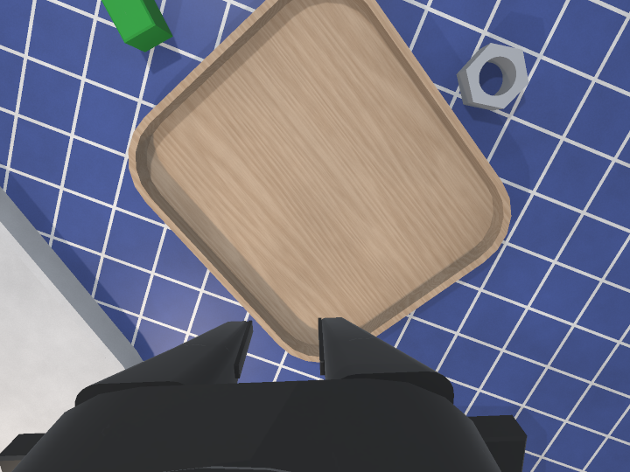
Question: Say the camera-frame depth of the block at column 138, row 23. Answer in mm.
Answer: Approximately 205 millimetres.

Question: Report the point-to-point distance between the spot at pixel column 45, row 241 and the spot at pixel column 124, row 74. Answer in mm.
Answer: Approximately 131 millimetres.

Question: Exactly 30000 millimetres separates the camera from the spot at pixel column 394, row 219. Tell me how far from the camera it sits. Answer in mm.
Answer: Roughly 252 millimetres. The 30000 millimetres figure must have the wrong number or unit.

